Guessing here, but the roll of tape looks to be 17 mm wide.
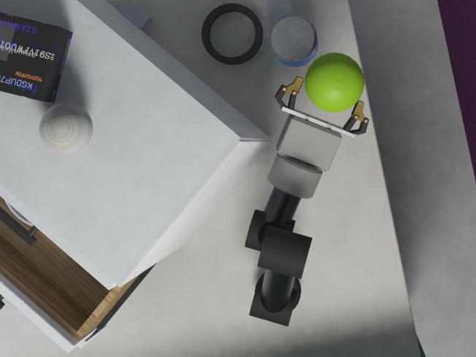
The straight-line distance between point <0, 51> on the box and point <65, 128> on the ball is 108 mm.
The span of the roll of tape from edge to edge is 98 mm.
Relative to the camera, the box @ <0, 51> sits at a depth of 1153 mm.
